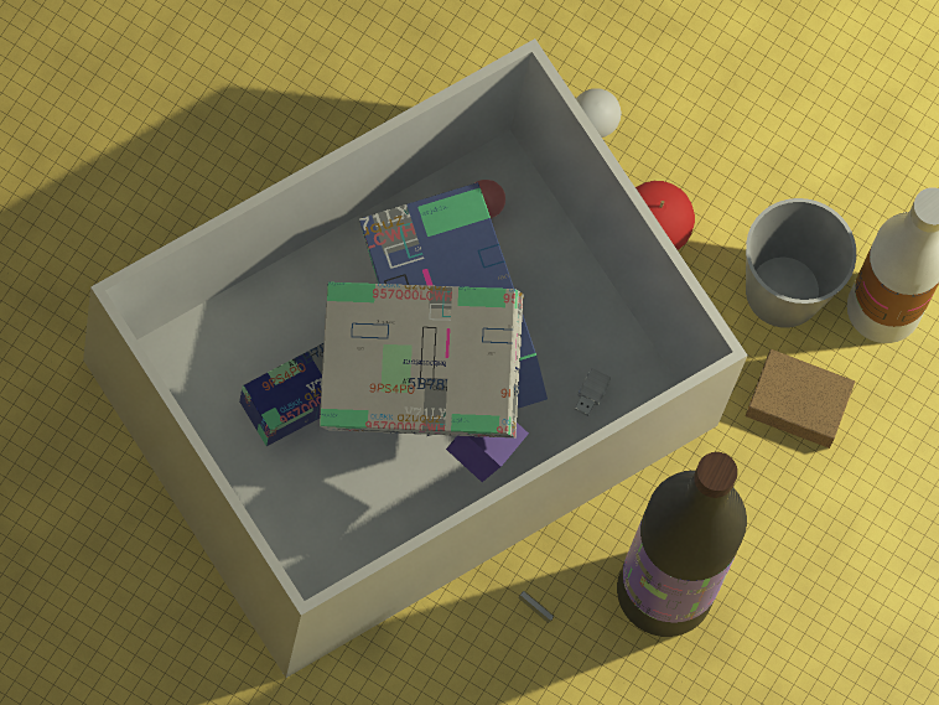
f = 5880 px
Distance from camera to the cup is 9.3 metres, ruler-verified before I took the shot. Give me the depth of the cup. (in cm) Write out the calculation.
Distance from the camera ≈ 930.0 cm, as given
No estimate is needed, so the answer is 930.0 cm.
